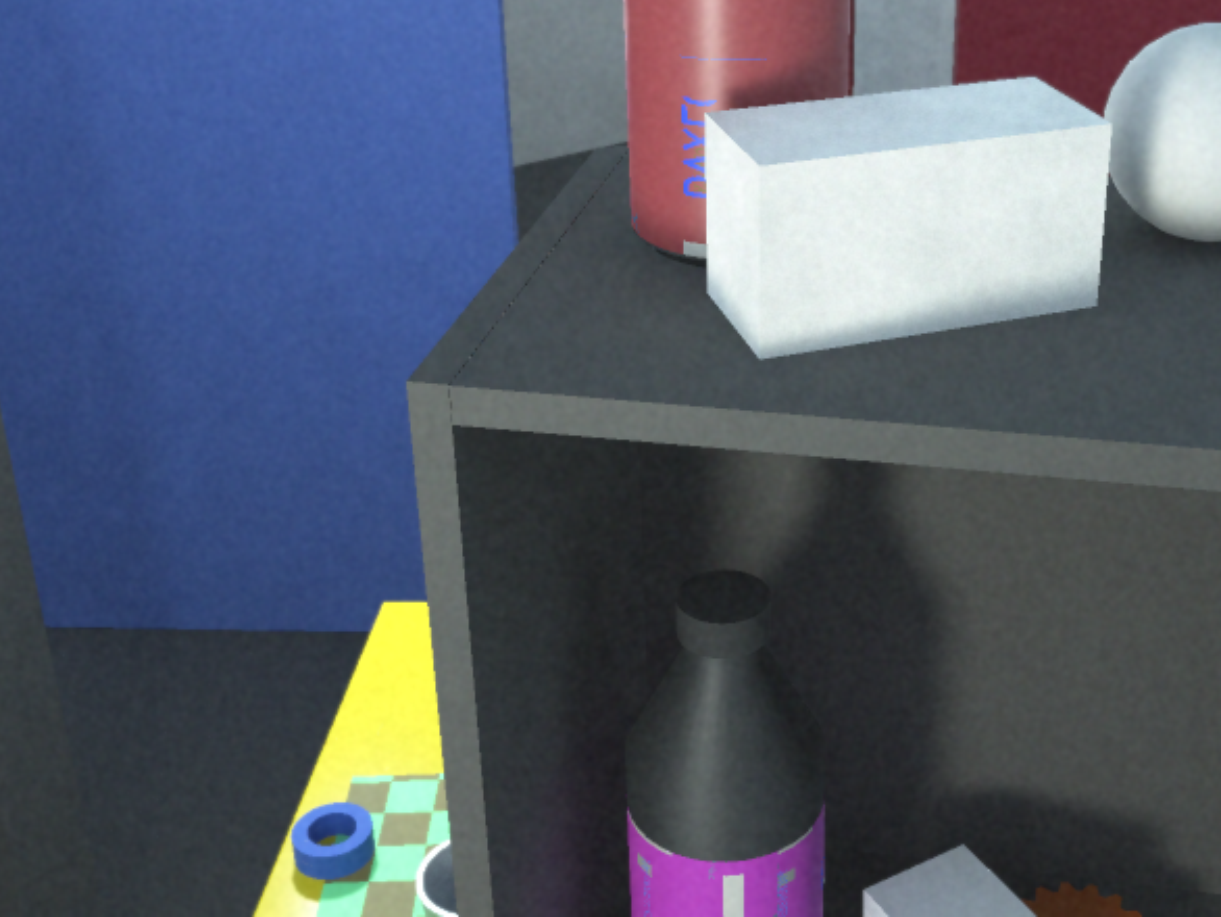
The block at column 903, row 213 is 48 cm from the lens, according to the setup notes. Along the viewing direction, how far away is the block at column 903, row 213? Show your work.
Distance = 48.0 cm (from the question)
So the depth is 48.0 cm.
